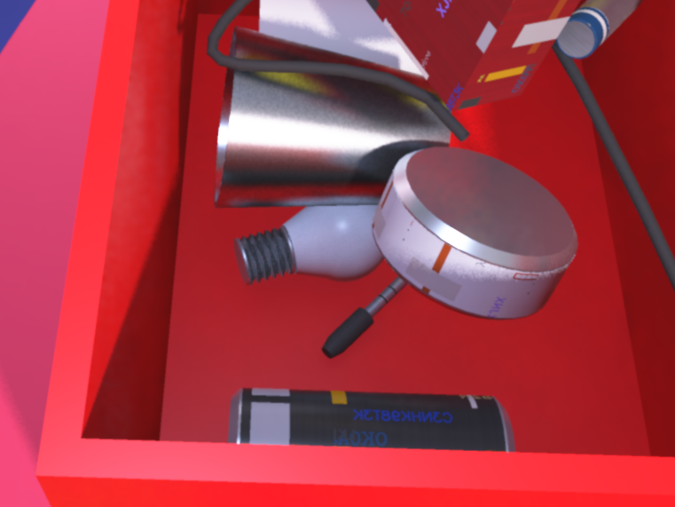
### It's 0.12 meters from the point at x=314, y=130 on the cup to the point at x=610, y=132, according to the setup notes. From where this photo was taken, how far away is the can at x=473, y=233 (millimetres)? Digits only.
395

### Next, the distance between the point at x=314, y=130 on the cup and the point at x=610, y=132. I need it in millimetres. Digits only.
120

